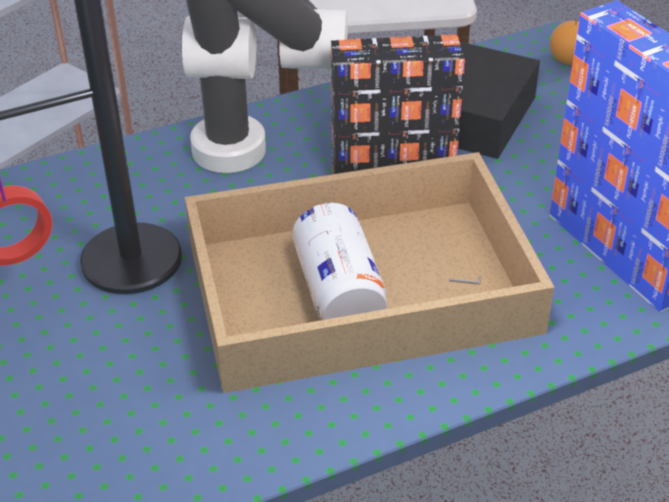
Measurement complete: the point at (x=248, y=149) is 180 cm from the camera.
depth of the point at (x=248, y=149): 180 cm
